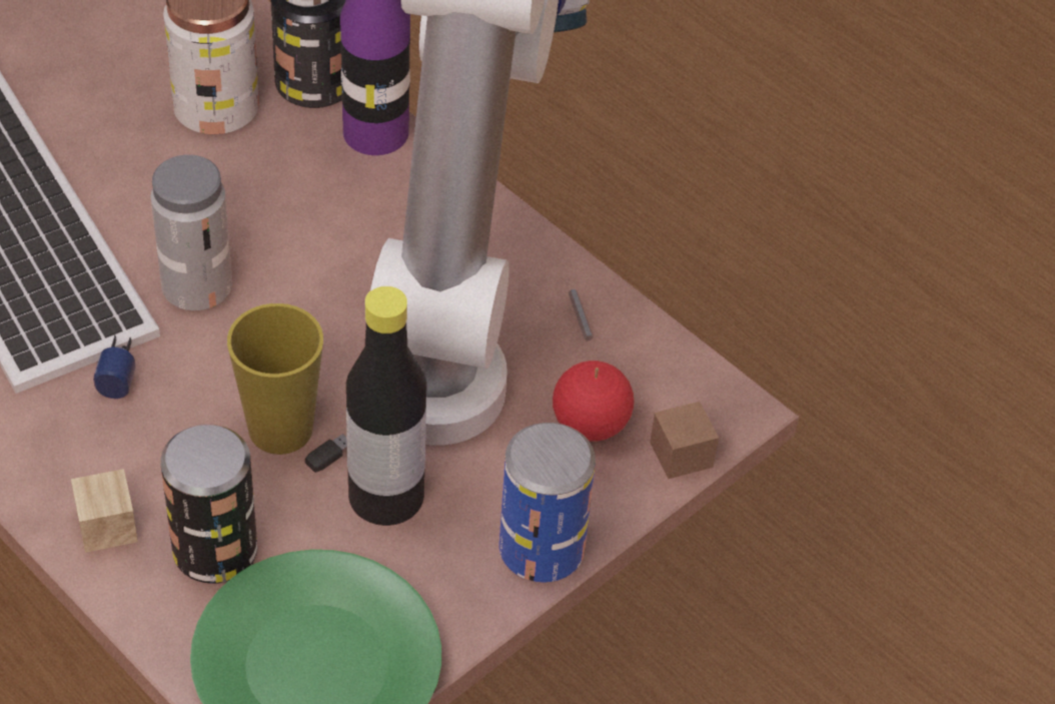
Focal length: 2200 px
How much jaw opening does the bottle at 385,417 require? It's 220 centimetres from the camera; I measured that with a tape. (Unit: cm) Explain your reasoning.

Depth = 220.0 cm (as stated)
Opposite edges: (346, 405), (425, 405)
Span in pixels = 425 - 346 = 79 px
Actual span = depth · span in pixels / focal length = 220.0 · 79 / 2200 = 7.9 cm
